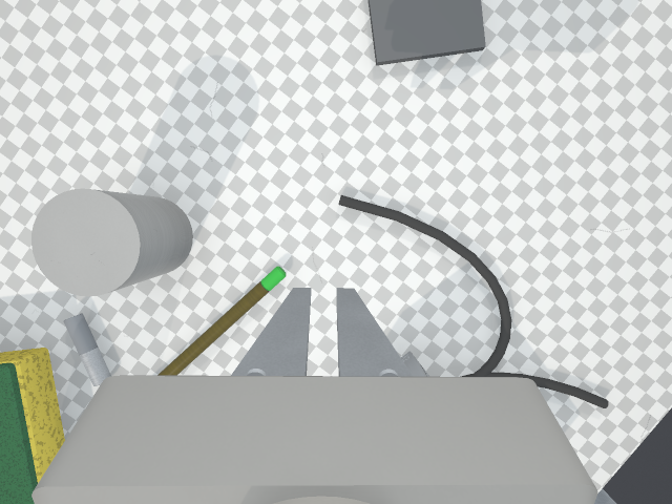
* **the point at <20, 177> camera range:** 0.24m
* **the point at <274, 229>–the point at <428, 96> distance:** 0.12m
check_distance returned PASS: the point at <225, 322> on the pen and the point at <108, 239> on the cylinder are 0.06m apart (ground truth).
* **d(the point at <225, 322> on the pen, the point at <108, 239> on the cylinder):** 0.06m
